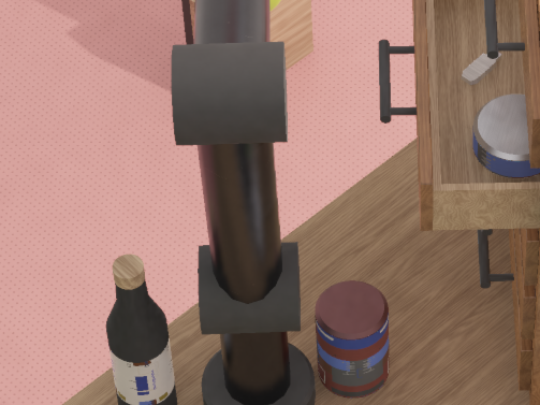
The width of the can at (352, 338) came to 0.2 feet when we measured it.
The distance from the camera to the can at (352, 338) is 7 feet.
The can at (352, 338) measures 0.2 feet across.
